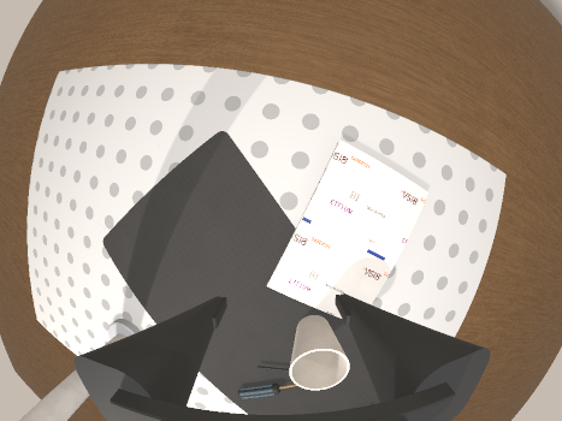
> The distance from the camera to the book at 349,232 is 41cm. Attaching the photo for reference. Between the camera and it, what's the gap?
Depth: 41cm.
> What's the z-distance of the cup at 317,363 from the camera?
The camera is 37cm from the cup at 317,363.
